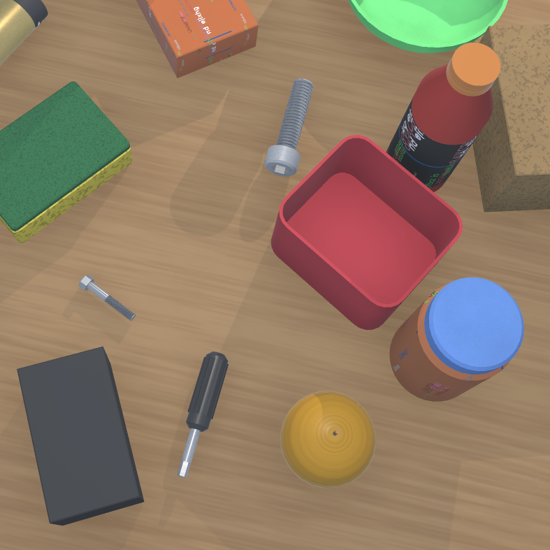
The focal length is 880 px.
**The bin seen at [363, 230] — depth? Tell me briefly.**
Close to 65.5 cm.

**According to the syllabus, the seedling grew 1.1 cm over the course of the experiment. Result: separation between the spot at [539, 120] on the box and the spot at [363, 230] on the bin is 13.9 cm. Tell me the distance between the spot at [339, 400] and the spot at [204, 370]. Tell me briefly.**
9.3 cm

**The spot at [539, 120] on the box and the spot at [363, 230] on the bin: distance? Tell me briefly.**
13.9 cm, as you mentioned.

